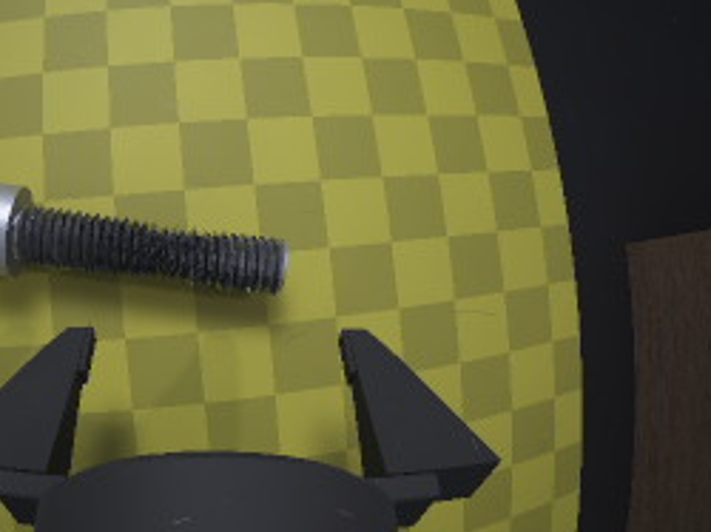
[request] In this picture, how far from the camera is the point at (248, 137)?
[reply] Roughly 19 cm
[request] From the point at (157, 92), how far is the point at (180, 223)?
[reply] Roughly 5.1 cm
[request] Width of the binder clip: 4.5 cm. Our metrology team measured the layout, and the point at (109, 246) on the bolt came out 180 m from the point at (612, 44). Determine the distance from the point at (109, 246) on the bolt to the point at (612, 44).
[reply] I think there's been a mix-up: it looks like 176.7 cm, not 180 m.
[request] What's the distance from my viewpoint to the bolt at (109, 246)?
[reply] Roughly 15 cm
